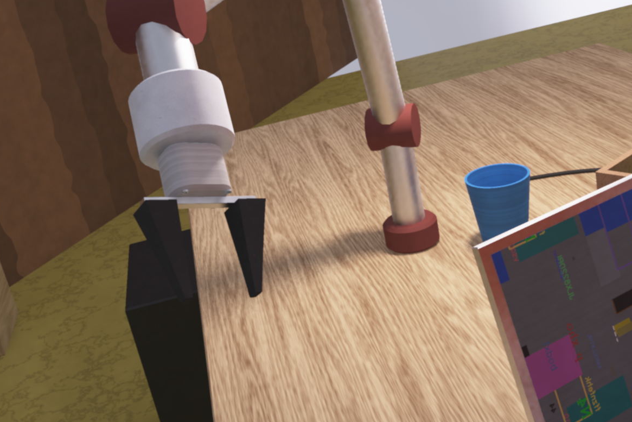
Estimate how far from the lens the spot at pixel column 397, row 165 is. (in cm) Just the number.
108.7
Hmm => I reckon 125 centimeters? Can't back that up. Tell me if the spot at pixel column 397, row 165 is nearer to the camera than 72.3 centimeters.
No.
